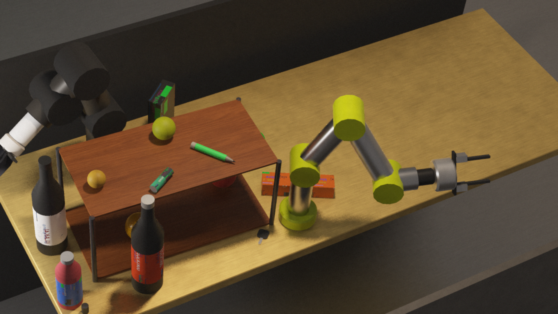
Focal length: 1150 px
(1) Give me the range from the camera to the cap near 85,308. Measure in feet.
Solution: roughly 8.8 ft
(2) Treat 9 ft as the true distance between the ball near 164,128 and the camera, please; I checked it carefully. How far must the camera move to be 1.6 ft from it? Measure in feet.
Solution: 7.4 ft
